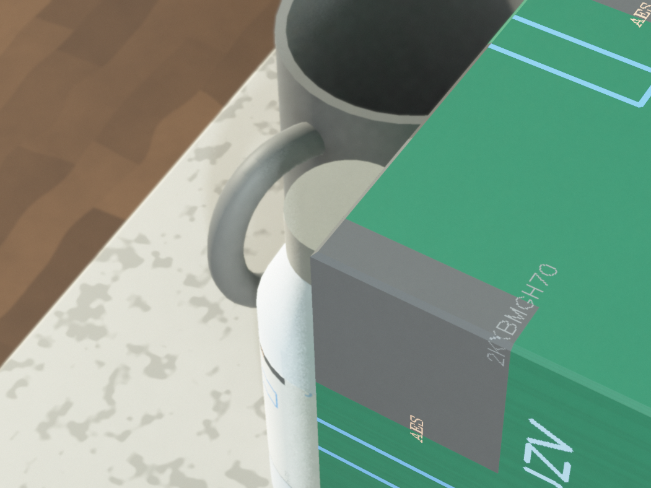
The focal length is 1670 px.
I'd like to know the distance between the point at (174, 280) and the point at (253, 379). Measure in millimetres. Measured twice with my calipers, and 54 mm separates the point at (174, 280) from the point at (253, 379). 54mm
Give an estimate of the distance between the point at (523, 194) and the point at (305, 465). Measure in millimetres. 241mm
